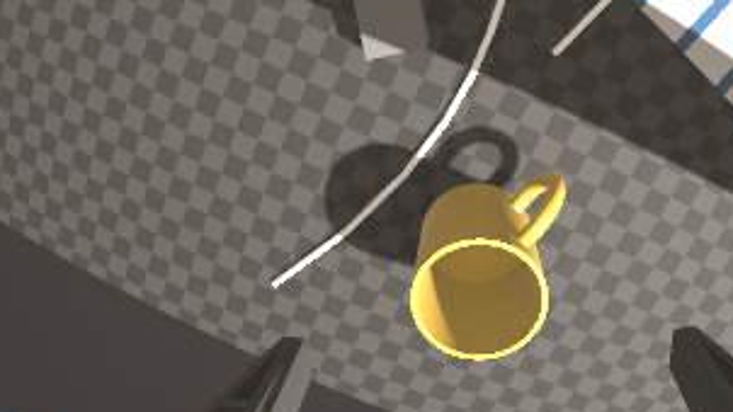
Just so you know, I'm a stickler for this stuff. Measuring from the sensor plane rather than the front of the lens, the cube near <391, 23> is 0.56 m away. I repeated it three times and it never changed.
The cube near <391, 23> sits 0.56 m from the camera.
